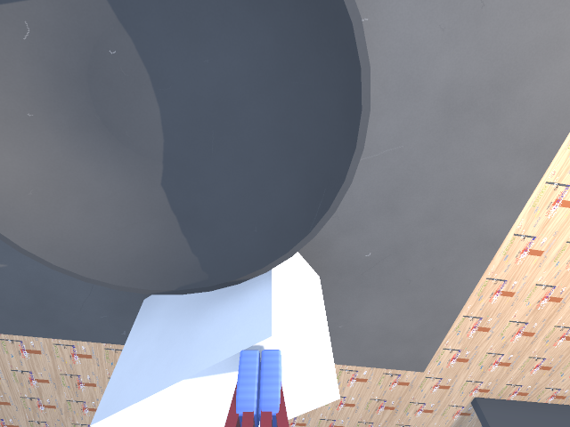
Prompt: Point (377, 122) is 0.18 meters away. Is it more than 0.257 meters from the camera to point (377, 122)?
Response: No

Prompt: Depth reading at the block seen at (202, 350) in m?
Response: 0.16 meters

